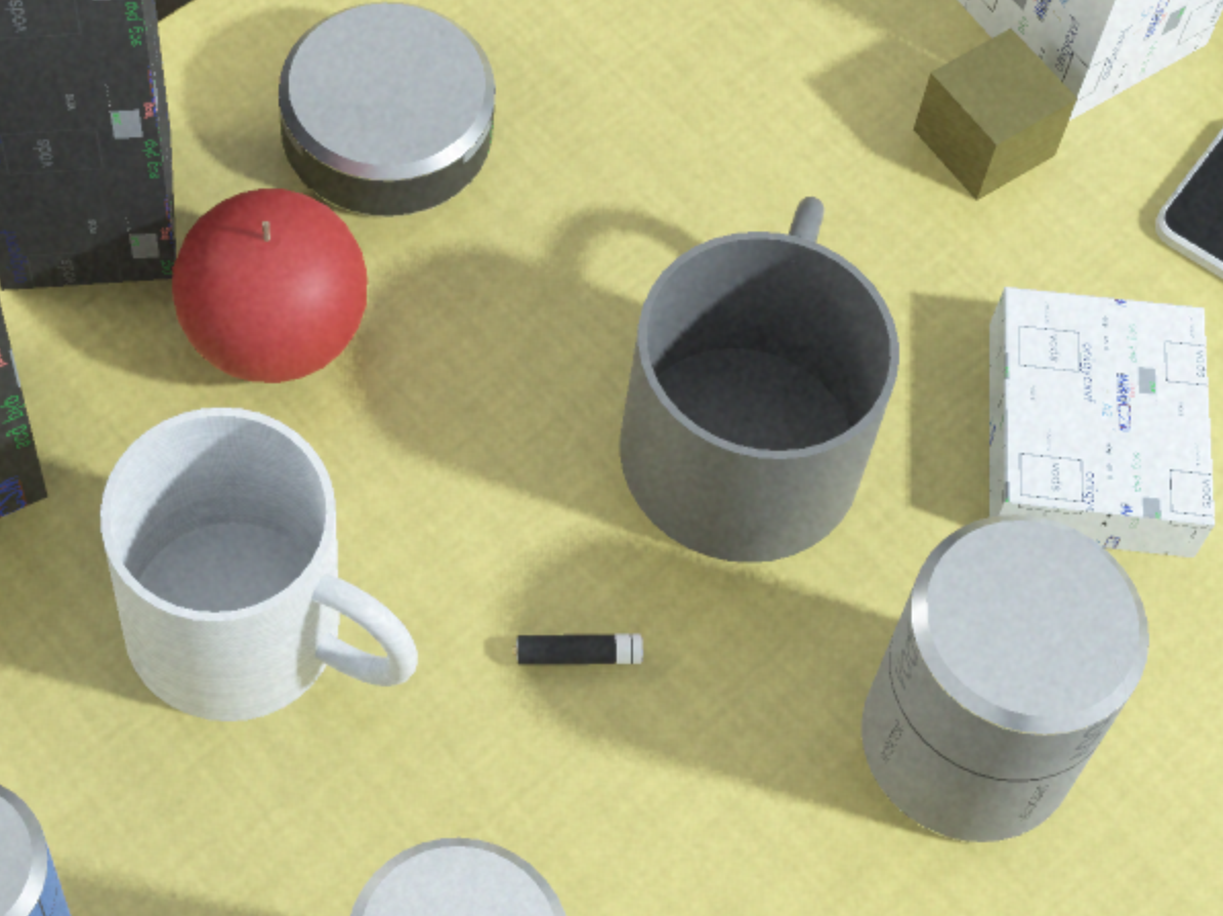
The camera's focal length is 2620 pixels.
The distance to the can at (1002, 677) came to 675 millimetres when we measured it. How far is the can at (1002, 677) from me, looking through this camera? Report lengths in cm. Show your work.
Distance = 67.5 cm (given)
No estimate is needed, so the answer is 67.5 cm.
